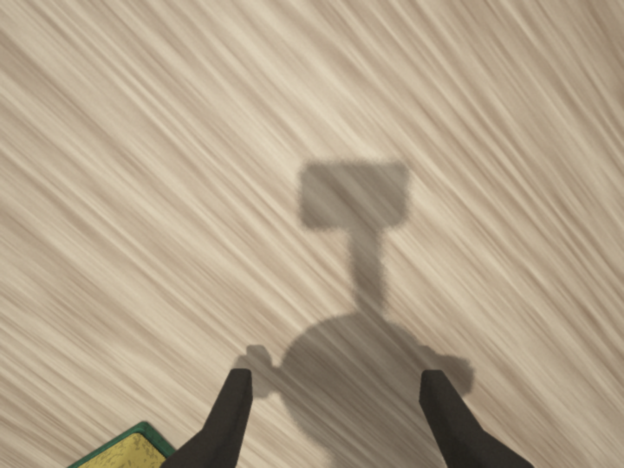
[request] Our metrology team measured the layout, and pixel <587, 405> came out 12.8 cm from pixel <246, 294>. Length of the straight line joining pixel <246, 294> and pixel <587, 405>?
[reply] 12.8 cm
